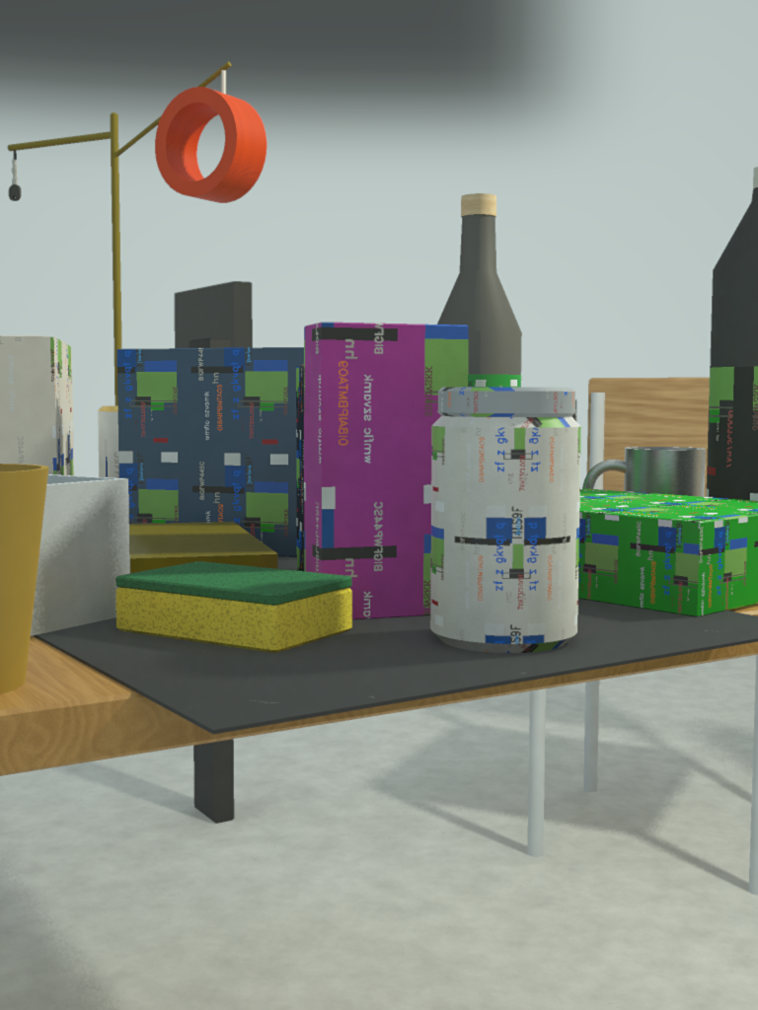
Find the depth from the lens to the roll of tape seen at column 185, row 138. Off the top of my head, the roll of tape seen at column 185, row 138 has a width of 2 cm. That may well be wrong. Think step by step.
Real span ≈ 11.5 cm
Edges: (156, 131), (264, 158)
Apparent span = sqrt((264 - 156)^2 + (158 - 131)^2) = 111 px
Focal length ≈ 1180 px
Distance = focal length * real span / apparent span = 1180 * 11.5 / 111 = 122.3 cm
